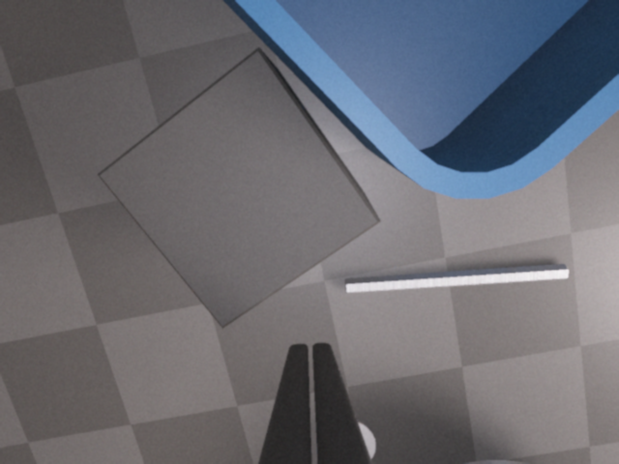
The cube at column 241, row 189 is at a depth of 110 mm.
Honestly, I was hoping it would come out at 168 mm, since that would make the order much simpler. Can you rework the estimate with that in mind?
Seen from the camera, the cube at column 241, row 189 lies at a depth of 110 mm.
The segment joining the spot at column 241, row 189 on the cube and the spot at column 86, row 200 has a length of 80 mm.
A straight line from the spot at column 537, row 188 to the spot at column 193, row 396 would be 145 mm long.
